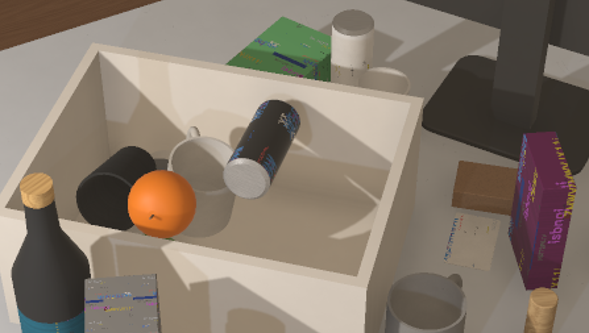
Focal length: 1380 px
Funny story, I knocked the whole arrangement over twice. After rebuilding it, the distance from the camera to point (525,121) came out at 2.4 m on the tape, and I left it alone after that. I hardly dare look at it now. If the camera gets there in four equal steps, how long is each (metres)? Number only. 0.6
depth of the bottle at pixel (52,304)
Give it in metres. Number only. 1.8
